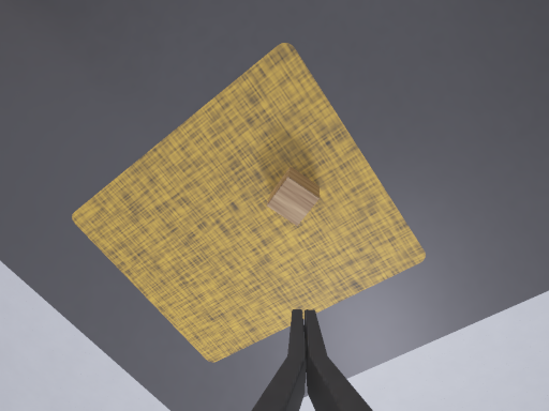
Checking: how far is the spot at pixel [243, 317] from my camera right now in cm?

38.7

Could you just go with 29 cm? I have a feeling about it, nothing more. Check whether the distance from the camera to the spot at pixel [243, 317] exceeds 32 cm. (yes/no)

yes

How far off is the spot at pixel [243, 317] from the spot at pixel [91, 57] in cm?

31.3

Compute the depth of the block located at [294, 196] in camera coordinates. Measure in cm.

28.6

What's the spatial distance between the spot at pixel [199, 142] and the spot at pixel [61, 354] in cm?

212.5

